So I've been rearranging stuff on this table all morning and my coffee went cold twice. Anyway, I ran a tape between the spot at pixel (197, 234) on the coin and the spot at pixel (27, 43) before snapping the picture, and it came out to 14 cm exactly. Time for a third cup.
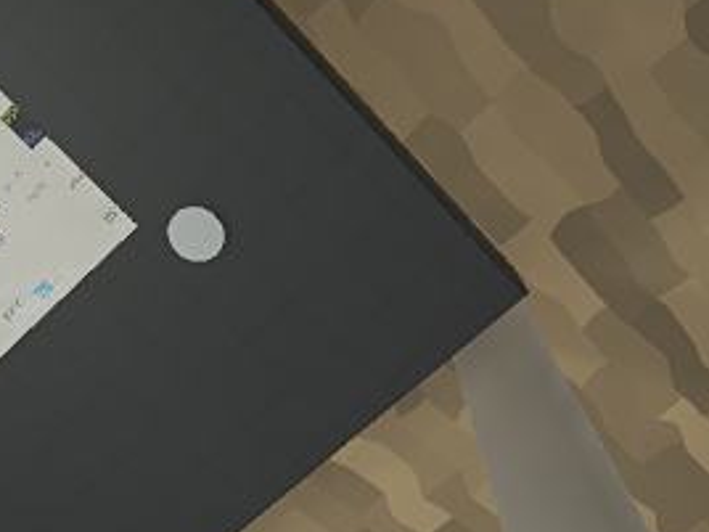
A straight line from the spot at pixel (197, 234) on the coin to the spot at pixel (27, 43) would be 14 cm long.
